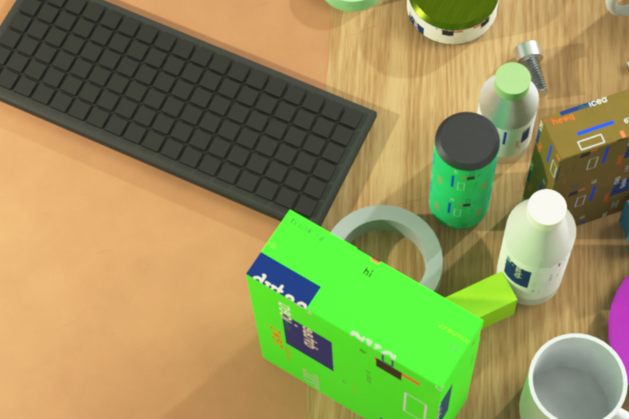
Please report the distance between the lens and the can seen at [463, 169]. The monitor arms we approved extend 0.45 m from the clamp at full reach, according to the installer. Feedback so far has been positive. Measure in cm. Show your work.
True span ≈ 5.2 cm
Edge pixels: (432, 167), (494, 173)
Span in pixels = sqrt((494 - 432)^2 + (173 - 167)^2) = 62 px
Focal length ≈ 1540 px
Distance from the camera = focal length * true span / span in pixels = 1540 * 5.2 / 62 = 129.2 cm
